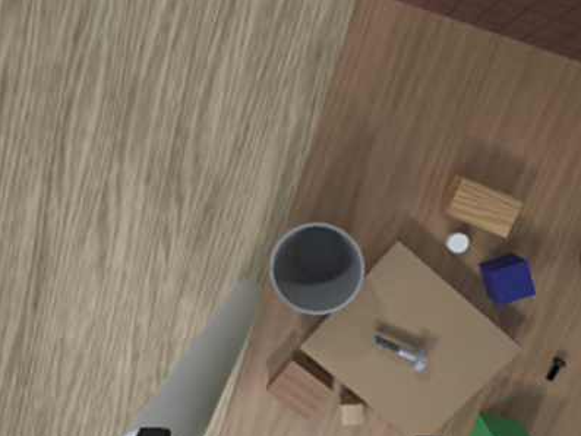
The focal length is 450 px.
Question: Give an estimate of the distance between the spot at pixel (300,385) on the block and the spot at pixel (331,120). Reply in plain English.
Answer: I get 28.3 centimeters.

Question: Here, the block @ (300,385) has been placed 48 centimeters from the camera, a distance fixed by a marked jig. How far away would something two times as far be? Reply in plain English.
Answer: That would be 96 centimeters.

